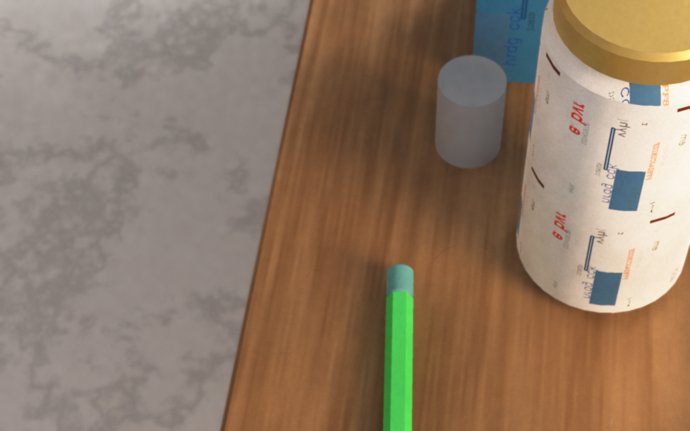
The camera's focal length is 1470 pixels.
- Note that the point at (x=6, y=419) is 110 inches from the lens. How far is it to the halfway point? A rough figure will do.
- 55 inches
